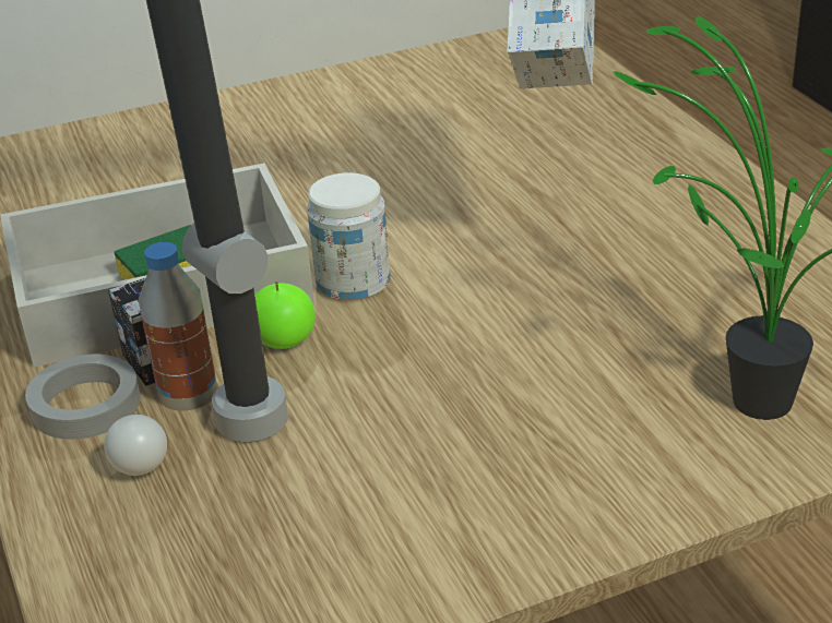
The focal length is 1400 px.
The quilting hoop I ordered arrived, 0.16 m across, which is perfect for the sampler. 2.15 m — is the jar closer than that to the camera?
Yes.

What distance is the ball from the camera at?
1.28 m.

